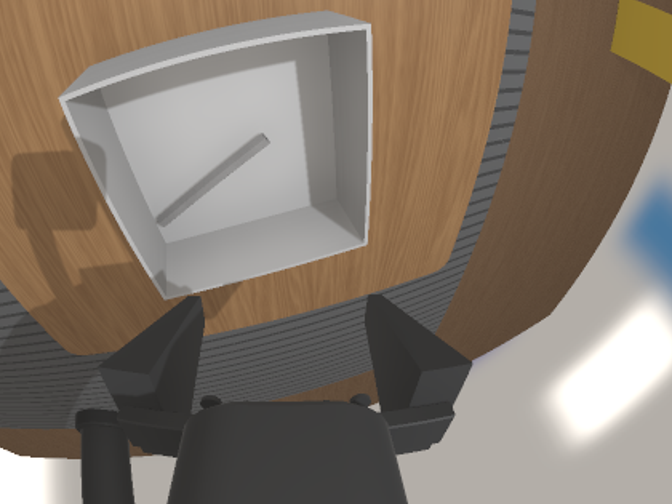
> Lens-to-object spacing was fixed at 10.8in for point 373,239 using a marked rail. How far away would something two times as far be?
21.6in
